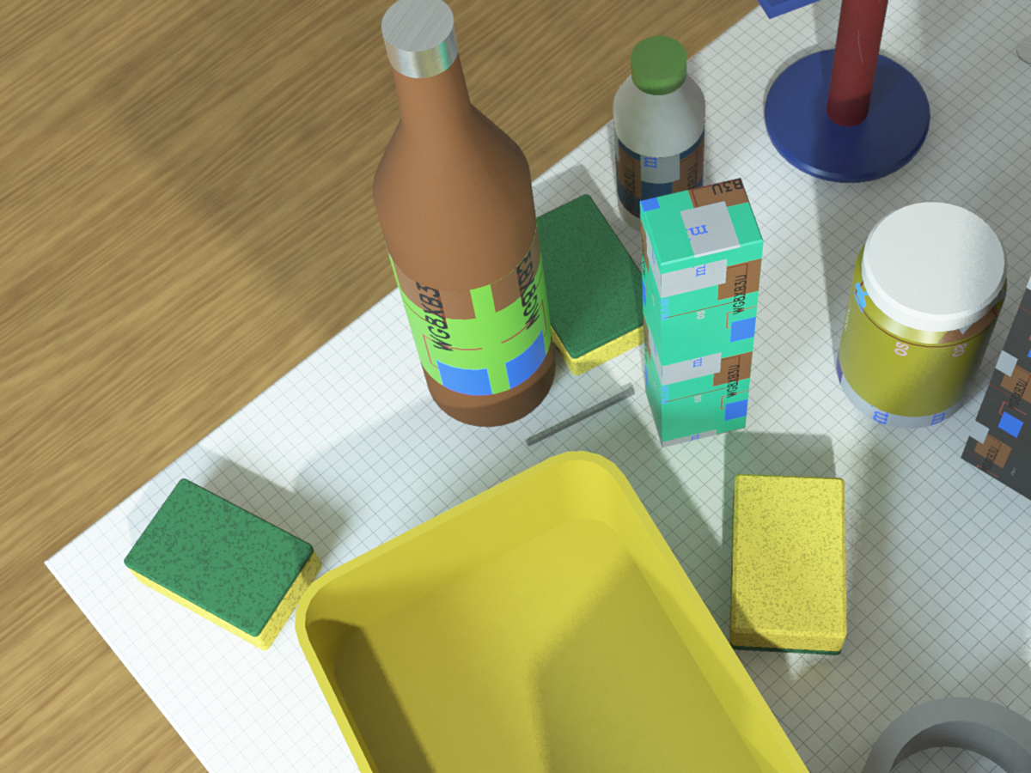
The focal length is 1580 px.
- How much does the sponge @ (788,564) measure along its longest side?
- About 9.2 cm.
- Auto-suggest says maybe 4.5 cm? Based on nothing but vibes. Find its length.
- About 9.2 cm.
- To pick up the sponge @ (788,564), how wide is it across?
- About 5.8 cm.
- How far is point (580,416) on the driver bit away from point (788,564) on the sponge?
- About 15 cm.
